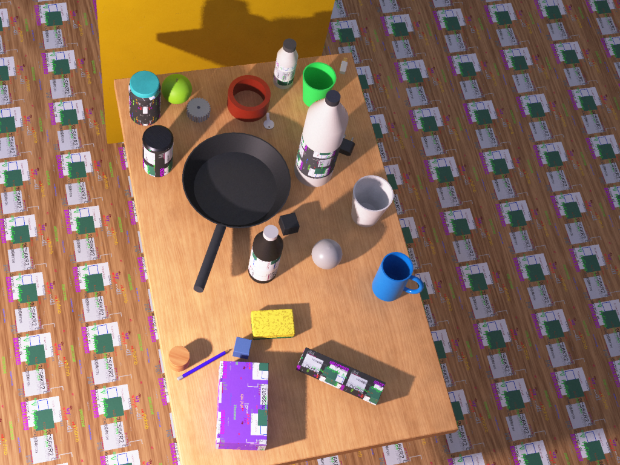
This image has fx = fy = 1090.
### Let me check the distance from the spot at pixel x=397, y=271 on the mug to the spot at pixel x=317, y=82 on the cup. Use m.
Close to 0.51 m.

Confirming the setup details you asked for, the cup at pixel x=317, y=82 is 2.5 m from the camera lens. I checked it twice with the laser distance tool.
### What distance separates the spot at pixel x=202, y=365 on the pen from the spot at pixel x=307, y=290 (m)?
It comes to 0.28 m.

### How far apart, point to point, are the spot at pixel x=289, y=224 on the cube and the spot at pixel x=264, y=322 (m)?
Straight line: 0.23 m.

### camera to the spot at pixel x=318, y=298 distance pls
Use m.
Depth: 2.3 m.

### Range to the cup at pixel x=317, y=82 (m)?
It's 2.5 m away.

